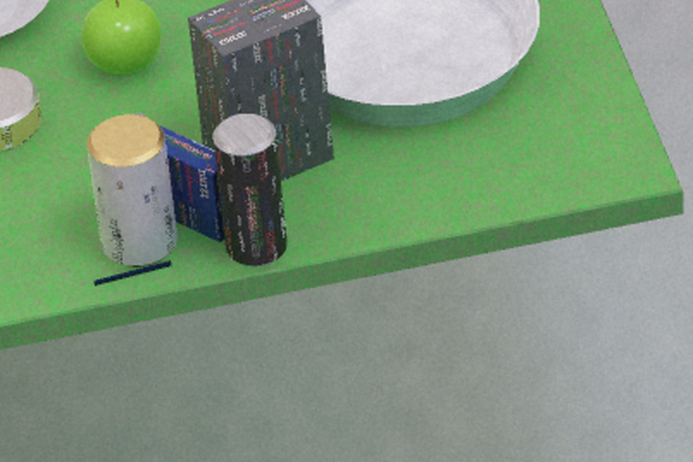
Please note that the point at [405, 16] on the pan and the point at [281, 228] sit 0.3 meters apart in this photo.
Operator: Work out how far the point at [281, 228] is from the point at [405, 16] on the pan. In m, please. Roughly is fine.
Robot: I get 0.3 meters.
